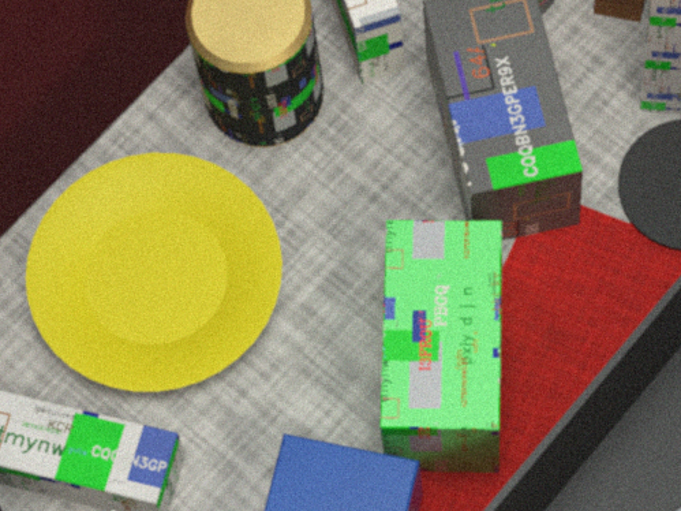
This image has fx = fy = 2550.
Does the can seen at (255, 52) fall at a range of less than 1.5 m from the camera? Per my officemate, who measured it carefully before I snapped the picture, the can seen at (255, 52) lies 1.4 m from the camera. Yes
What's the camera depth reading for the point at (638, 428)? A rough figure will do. Approx. 1.4 m
